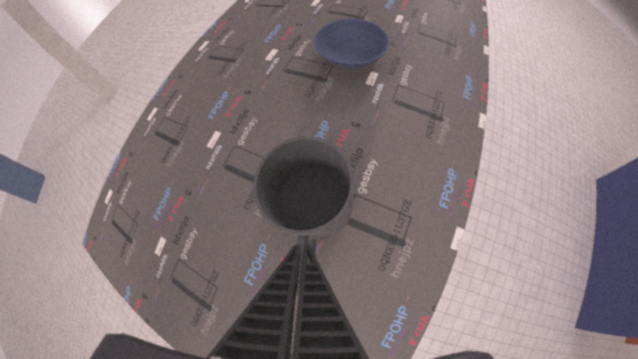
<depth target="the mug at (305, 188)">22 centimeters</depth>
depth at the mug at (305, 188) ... 22 centimeters
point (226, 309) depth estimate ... 19.5 centimeters
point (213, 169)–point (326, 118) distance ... 12.9 centimeters
